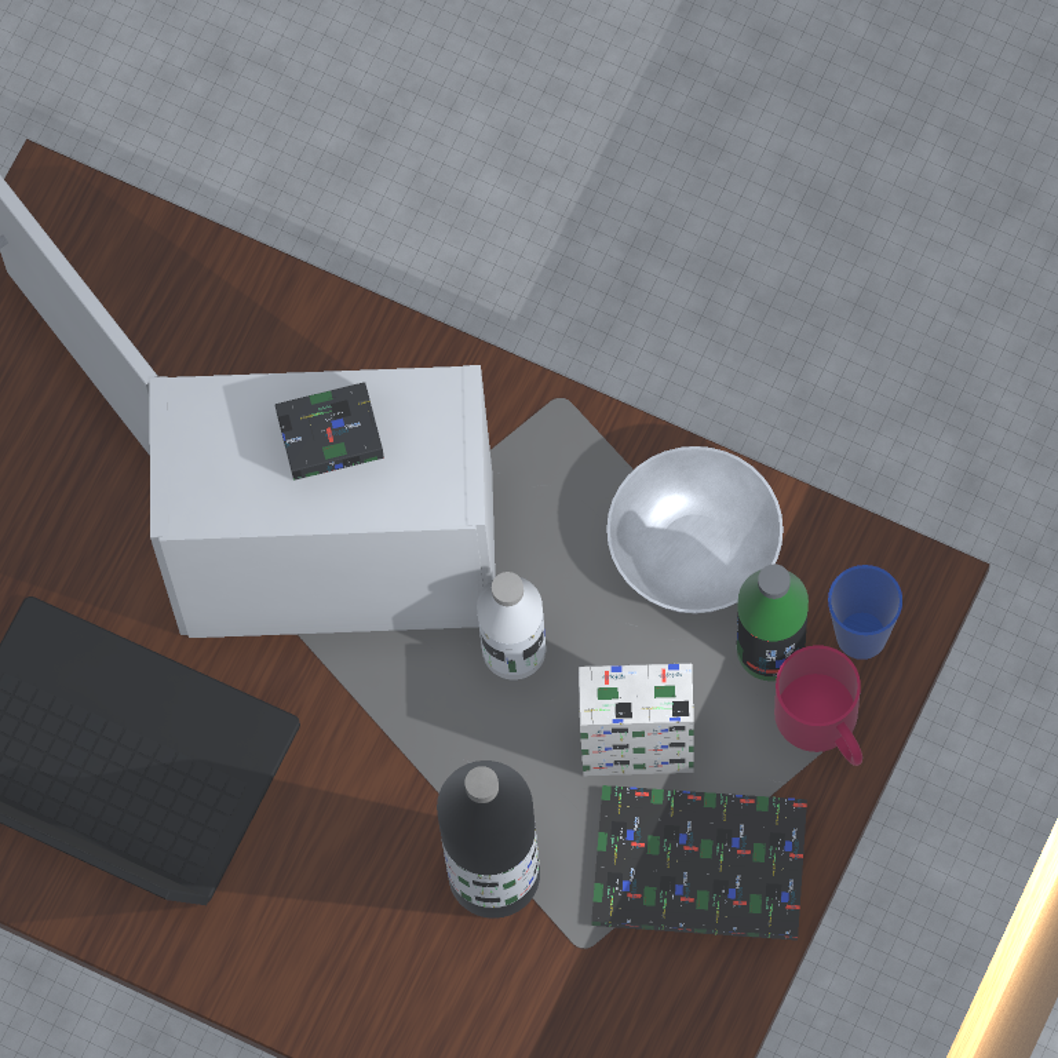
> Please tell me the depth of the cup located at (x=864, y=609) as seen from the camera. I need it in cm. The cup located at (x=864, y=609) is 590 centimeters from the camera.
590 centimeters
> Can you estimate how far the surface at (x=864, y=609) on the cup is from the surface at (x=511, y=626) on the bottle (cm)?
45 centimeters
